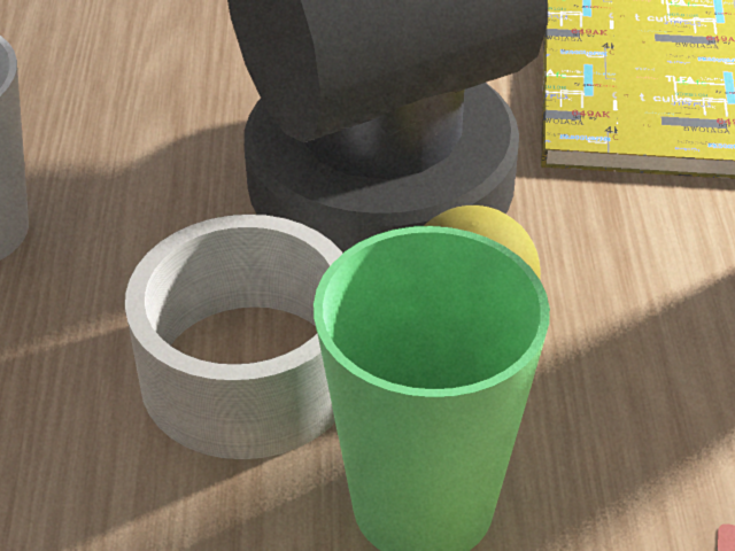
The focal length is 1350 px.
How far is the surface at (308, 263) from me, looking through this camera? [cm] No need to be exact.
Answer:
56 centimeters or so.
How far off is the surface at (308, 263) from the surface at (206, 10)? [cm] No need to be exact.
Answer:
Somewhere around 25 centimeters.
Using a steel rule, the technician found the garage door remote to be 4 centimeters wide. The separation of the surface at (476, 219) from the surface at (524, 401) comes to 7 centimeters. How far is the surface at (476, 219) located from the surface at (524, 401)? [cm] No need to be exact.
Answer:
The answer is 7 centimeters.
